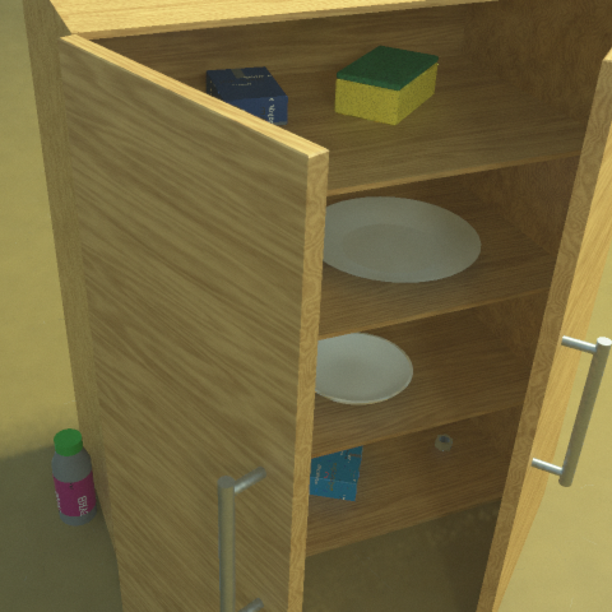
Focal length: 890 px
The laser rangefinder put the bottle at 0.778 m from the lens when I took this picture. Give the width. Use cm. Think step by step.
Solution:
Distance ≈ 77.8 cm, as given
Edge pixels: (54, 479), (92, 474)
Size in pixels = √((92 - 54)² + (479 - 474)²) = 38 px
Real size = distance · size in pixels / focal length = 77.8 · 38 / 890 = 3.3 cm
